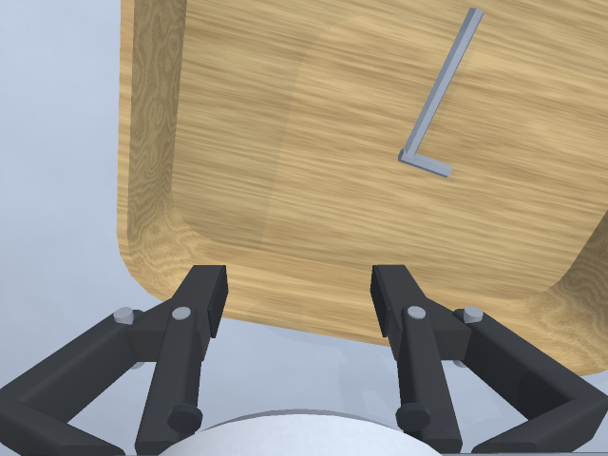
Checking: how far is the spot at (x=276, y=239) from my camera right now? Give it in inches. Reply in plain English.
The depth of the spot at (x=276, y=239) is 7.7 inches.
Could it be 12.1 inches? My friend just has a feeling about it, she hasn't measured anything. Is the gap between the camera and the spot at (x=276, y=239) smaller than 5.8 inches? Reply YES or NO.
NO
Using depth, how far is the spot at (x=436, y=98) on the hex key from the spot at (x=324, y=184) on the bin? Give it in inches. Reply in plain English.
The vector from the spot at (x=436, y=98) on the hex key to the spot at (x=324, y=184) on the bin has a length of 2.5 inches.
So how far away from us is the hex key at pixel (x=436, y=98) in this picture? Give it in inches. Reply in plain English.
The distance between the lens and the hex key at pixel (x=436, y=98) is 6.3 inches.
